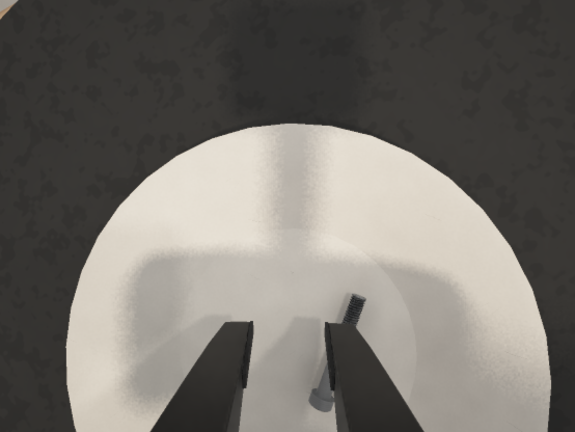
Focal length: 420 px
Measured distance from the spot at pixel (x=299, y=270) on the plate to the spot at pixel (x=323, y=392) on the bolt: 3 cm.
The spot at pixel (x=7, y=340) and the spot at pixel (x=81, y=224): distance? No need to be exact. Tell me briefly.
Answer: Straight line: 4 cm.
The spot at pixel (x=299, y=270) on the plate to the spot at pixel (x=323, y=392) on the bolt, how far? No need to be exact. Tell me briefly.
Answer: 3 cm
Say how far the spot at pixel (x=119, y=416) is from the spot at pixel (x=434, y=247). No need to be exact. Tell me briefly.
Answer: Straight line: 9 cm.
